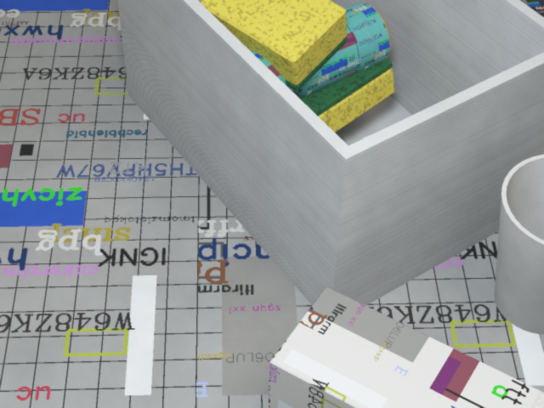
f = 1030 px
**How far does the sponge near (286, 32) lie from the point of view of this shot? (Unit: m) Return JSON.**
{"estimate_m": 0.76}

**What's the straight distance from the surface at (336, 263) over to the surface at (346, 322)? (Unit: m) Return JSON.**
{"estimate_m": 0.05}

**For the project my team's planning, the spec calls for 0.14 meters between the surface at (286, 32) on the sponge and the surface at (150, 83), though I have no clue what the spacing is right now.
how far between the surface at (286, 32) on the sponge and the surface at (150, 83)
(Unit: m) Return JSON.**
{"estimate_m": 0.15}

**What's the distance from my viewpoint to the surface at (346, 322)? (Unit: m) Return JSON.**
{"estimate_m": 0.67}

